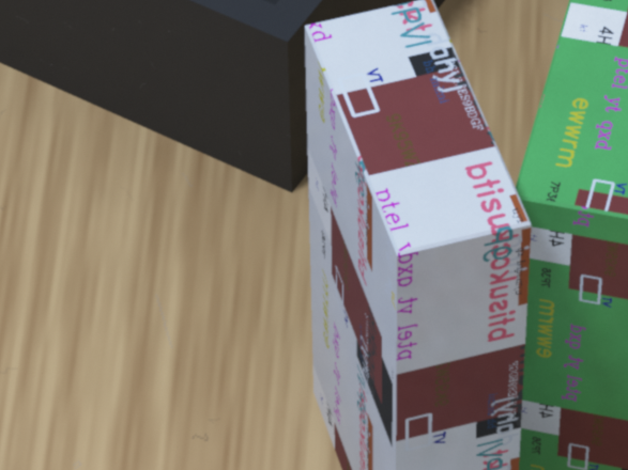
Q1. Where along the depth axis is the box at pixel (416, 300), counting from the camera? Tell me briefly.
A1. Close to 96.6 cm.

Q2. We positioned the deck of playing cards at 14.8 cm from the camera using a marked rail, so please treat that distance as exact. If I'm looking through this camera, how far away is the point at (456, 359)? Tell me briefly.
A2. Approximately 99.1 cm.

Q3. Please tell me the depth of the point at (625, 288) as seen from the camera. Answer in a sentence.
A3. Its depth is about 100.1 cm.

